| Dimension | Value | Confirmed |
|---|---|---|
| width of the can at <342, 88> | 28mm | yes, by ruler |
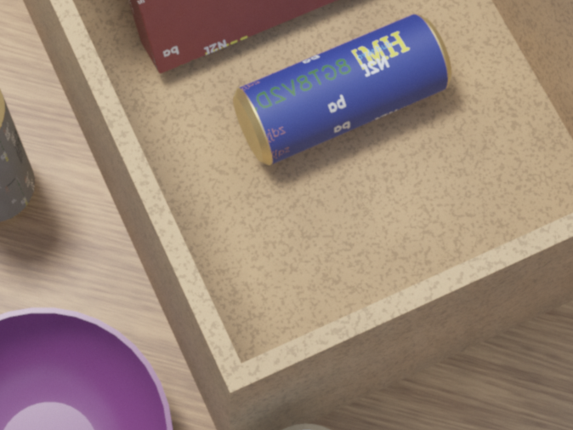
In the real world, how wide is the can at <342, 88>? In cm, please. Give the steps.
Physical span ≈ 2.8 cm, as given
So the width is 2.8 cm.
